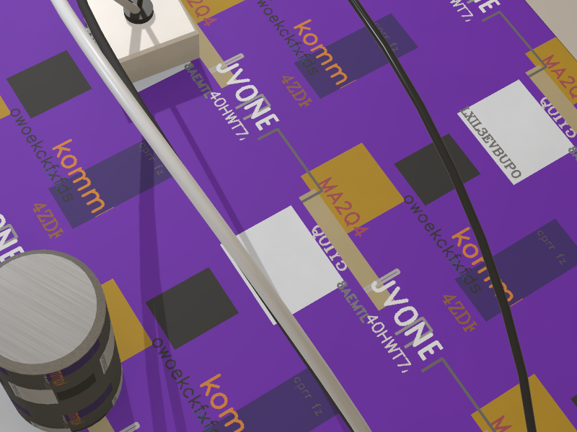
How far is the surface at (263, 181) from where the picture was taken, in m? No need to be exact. The range from the camera to the surface at (263, 181) is 0.73 metres.
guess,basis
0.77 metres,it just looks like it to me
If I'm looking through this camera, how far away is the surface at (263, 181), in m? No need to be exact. The distance from the camera to the surface at (263, 181) is 0.73 metres.
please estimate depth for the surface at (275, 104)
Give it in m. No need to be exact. The camera depth at the surface at (275, 104) is 0.75 metres.
